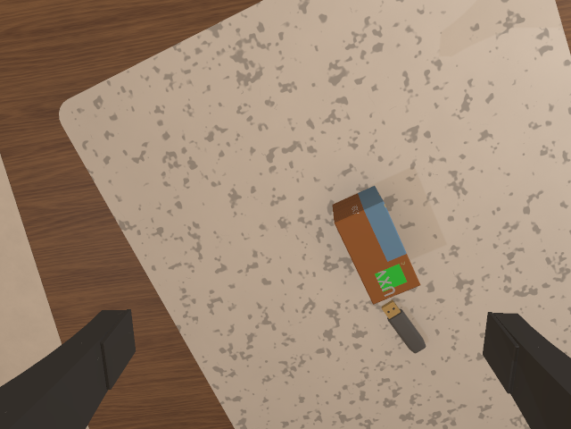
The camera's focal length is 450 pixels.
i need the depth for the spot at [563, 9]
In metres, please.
0.324 m.
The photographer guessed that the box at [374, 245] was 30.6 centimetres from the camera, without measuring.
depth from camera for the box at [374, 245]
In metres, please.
0.322 m.
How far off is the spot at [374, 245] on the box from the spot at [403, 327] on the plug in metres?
0.107 m.
